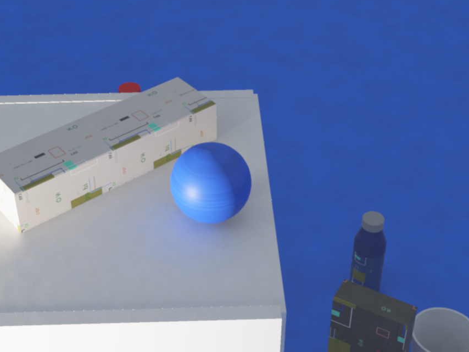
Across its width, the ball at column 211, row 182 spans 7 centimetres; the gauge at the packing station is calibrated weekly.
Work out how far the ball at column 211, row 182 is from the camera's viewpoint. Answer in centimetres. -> 74.2 cm
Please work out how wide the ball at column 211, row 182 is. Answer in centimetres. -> 7 cm
